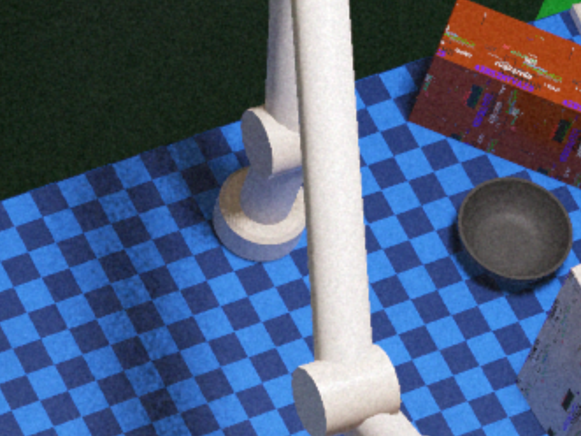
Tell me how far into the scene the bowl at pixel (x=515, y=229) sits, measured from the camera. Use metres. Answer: 4.44
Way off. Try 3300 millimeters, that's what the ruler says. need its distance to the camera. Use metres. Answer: 3.3
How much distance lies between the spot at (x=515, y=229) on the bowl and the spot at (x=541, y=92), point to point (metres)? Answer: 0.09
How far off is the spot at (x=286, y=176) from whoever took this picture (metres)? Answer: 3.19
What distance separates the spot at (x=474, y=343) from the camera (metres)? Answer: 3.26
